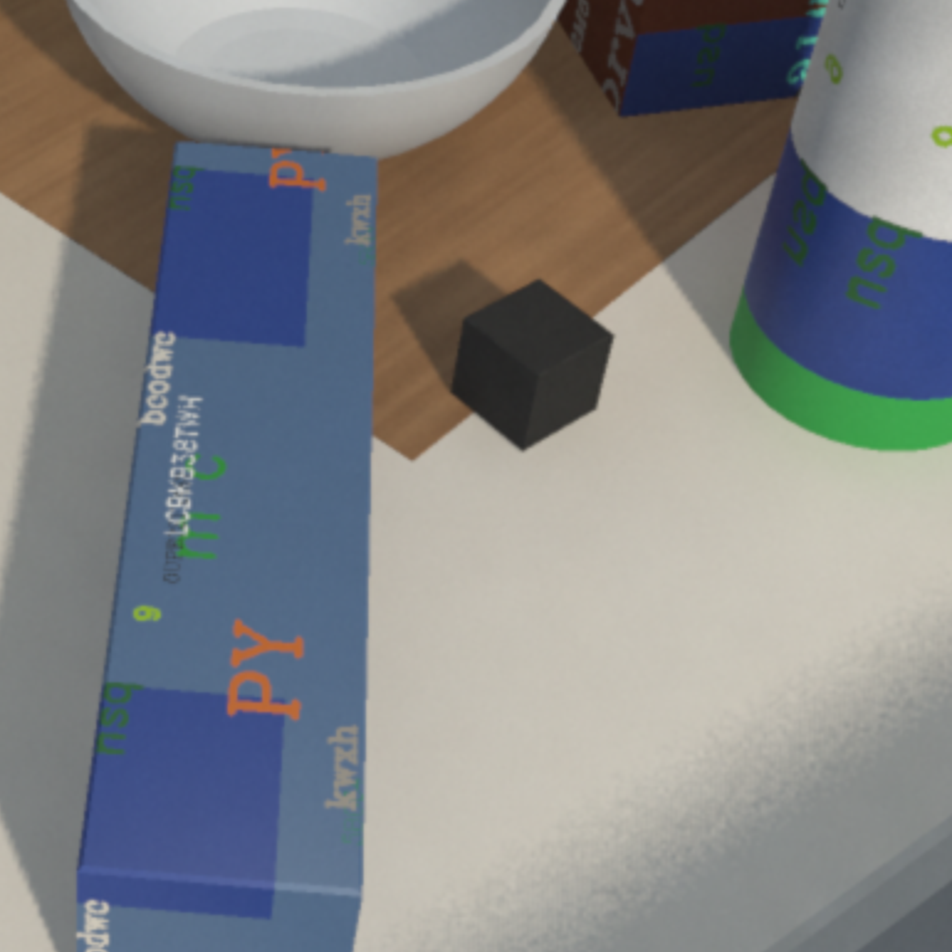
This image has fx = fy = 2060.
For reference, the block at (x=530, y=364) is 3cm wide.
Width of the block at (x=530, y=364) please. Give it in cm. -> 3cm
